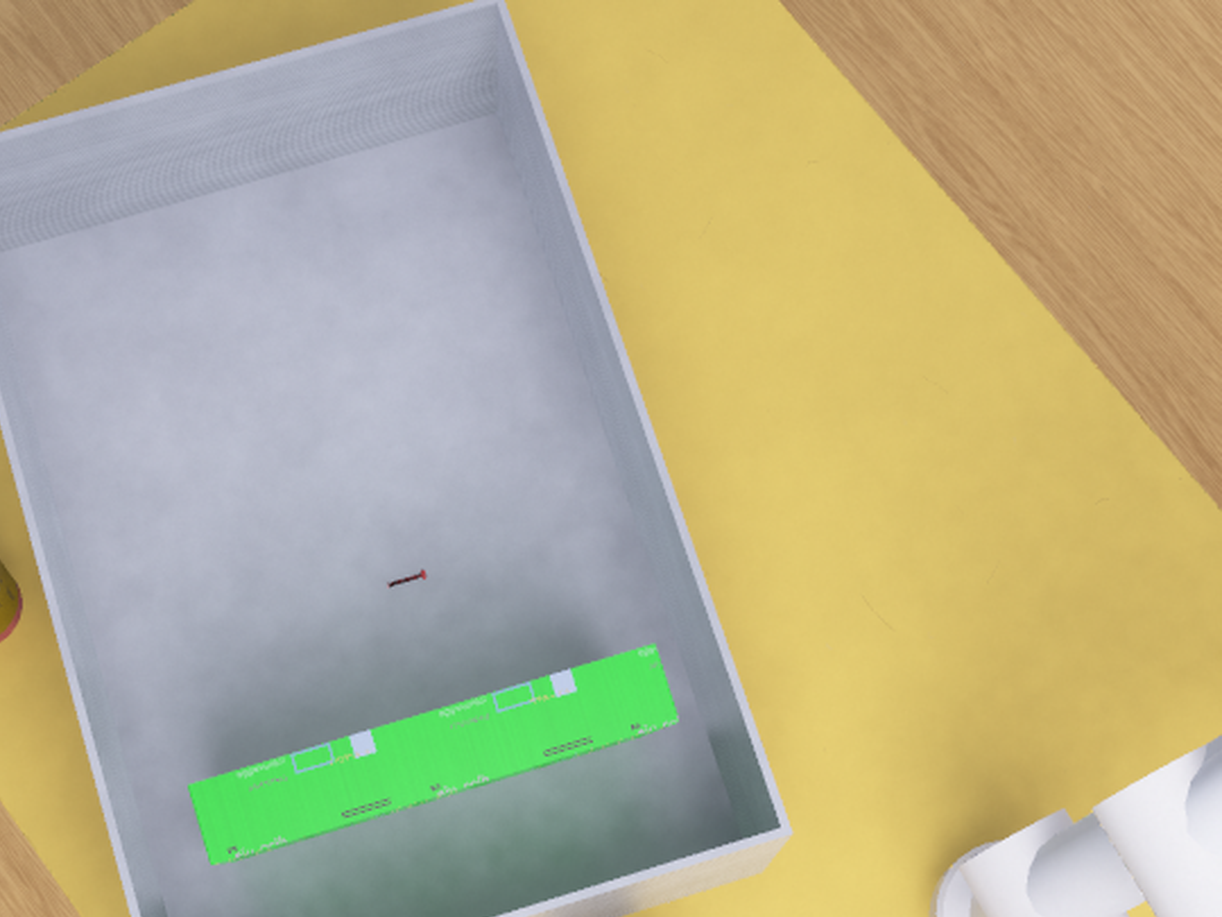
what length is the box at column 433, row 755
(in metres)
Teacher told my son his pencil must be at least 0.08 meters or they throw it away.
Approximately 0.3 meters.
